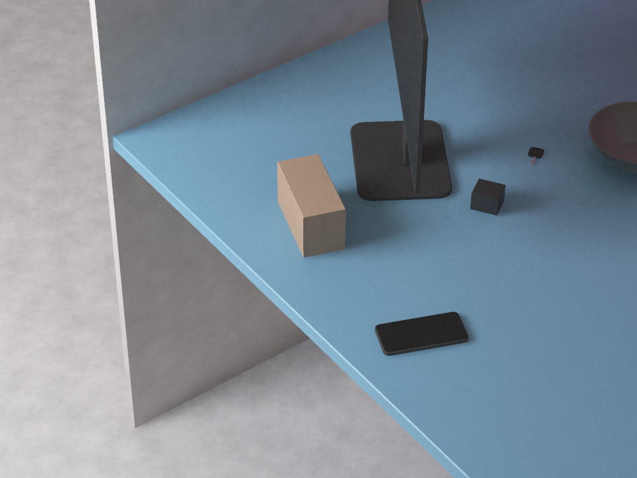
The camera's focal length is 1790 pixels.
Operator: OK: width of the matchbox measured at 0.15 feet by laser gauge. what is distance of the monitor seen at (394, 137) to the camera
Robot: 10.8 feet
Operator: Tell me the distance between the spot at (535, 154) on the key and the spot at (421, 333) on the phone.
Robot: 1.7 feet
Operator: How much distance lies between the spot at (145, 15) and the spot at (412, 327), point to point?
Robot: 2.5 feet
